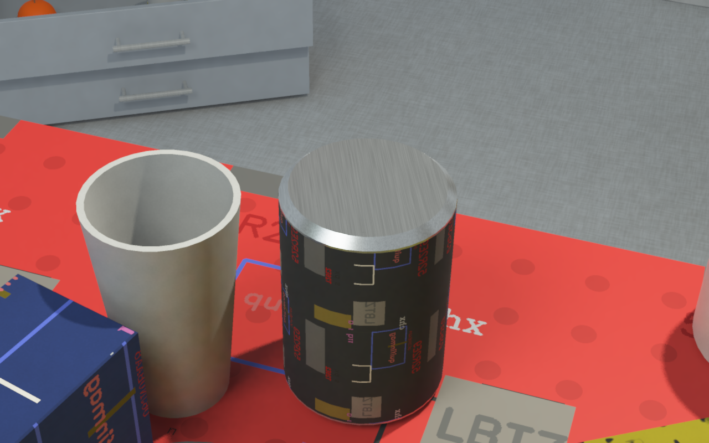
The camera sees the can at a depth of 20 in.
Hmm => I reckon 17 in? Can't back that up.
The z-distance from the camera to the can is 20 in.
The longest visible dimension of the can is 5 in.
